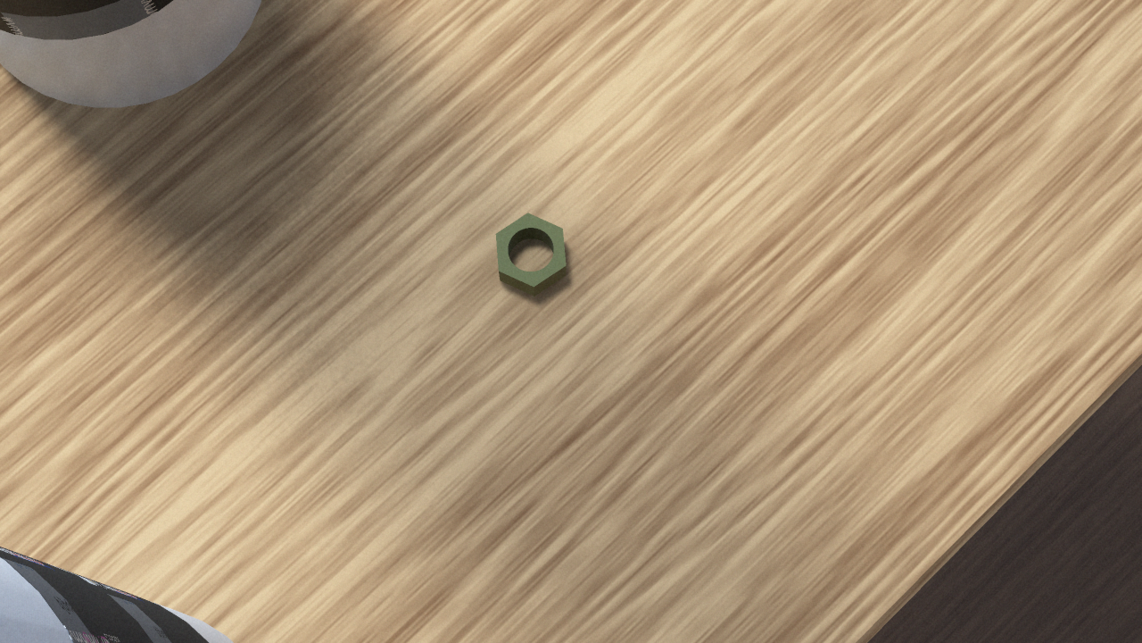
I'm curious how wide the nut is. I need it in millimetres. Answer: 16
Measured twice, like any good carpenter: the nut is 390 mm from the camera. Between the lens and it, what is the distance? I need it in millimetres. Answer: 390
